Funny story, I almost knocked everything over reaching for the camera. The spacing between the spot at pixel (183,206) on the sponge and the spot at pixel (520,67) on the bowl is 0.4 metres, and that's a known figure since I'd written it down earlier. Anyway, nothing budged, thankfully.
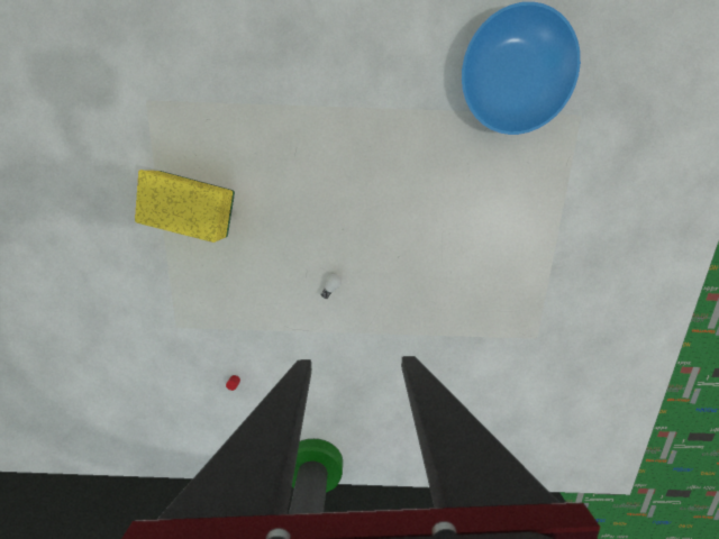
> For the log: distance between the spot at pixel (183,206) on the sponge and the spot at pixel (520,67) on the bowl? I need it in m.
0.4 metres.
